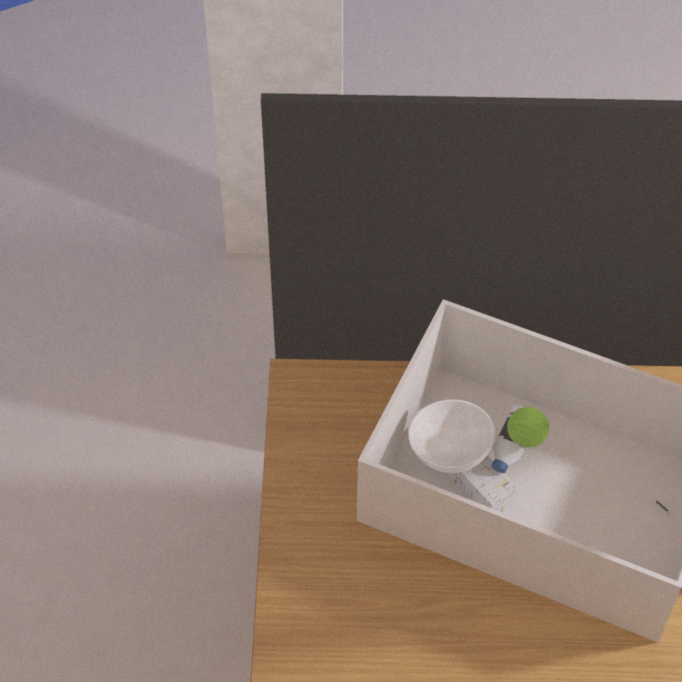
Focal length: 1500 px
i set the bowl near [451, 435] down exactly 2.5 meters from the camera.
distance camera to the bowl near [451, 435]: 2.5 meters.
